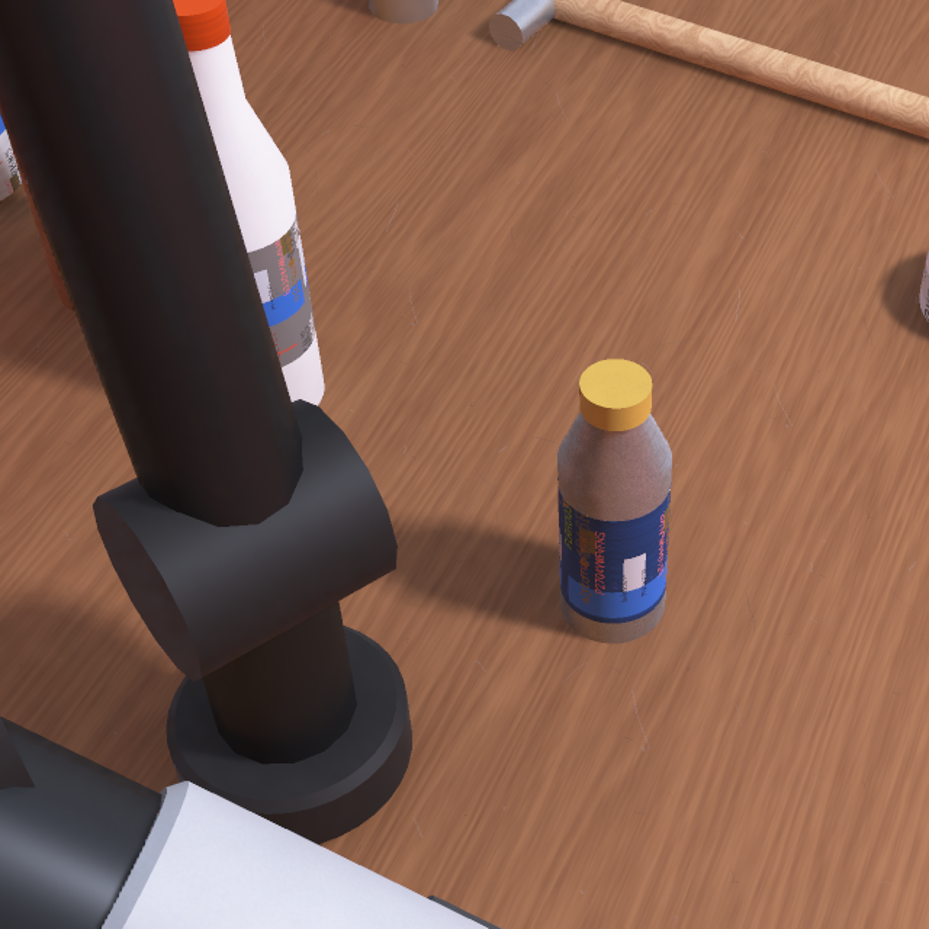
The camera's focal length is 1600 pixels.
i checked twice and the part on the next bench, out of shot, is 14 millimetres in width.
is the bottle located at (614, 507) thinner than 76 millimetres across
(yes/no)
Yes.
